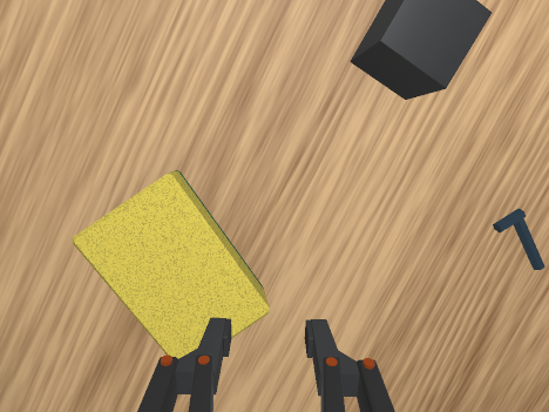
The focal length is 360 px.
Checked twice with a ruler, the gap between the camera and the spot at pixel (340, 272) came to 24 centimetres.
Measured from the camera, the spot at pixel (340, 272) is 24 centimetres away.
